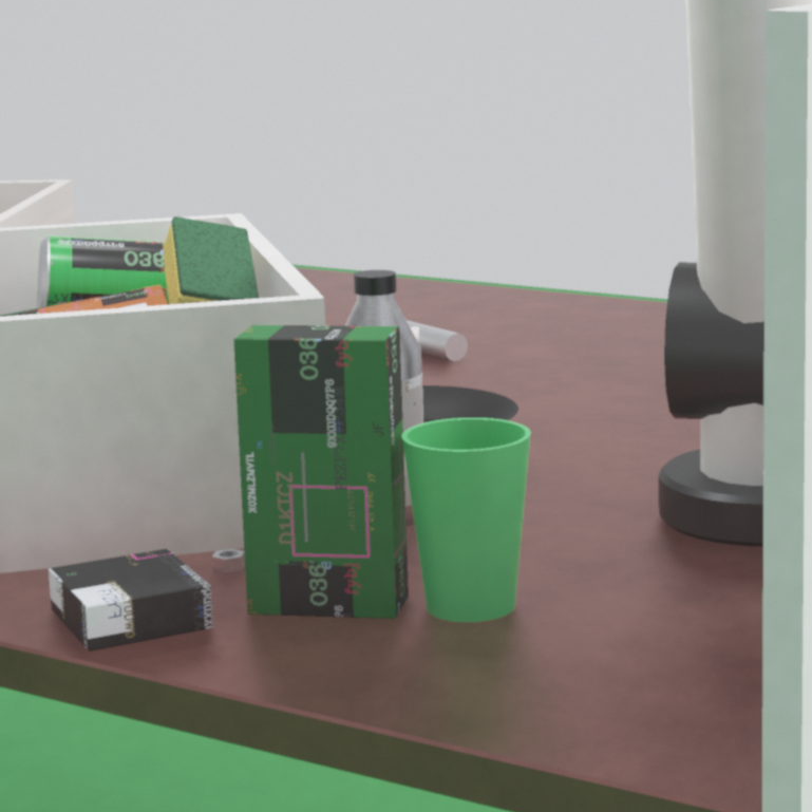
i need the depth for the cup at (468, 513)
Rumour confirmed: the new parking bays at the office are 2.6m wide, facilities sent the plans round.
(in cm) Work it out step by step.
Actual size: about 12.9 cm
Edges: (466, 418), (466, 621)
Apparent size = 621 - 418 = 203 px
Focal length: about 2050 px
Distance = focal length * actual size / apparent size = 2050 * 12.9 / 203 = 130.3 cm
